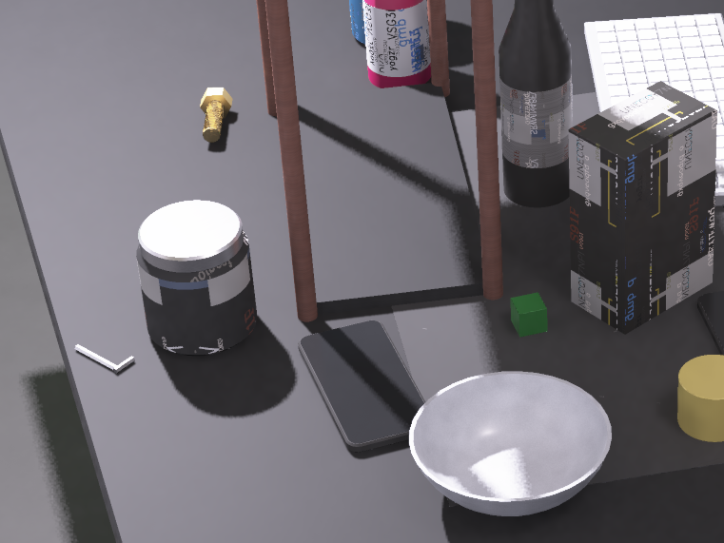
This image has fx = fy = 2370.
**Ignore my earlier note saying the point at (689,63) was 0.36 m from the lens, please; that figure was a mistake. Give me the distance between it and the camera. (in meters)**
That's 2.15 m.

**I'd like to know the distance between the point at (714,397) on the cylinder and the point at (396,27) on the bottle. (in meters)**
approx 0.57 m

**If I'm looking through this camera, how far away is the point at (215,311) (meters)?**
Around 1.84 m.

